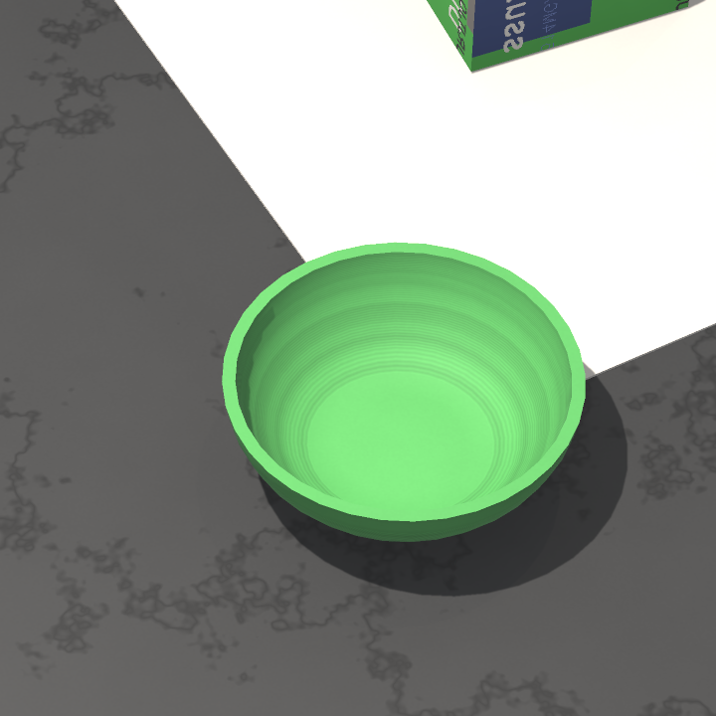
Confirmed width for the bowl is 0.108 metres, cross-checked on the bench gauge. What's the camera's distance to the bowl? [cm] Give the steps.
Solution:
Actual size ≈ 10.8 cm (from the question)
Opposite edges: (224, 392), (584, 392)
Apparent size = 584 − 224 = 360 px
Focal length ≈ 4170 px
Distance from the camera = focal length × actual size ÷ apparent size = 4170 × 10.8 ÷ 360 = 125.1 cm
